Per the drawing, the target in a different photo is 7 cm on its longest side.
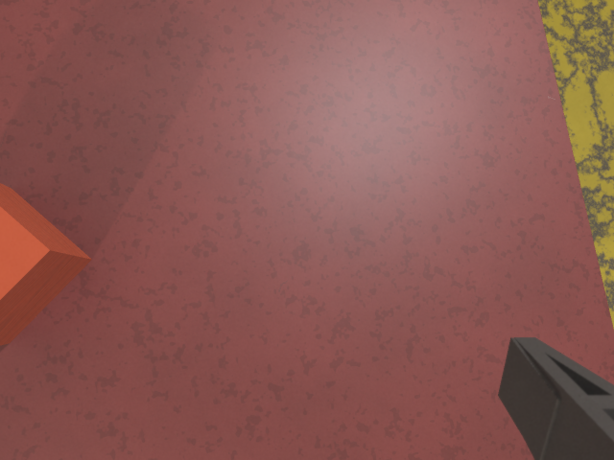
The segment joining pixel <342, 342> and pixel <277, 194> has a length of 8.4 cm.
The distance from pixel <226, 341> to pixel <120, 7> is 18.4 cm.
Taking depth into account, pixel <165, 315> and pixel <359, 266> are 10.1 cm apart.
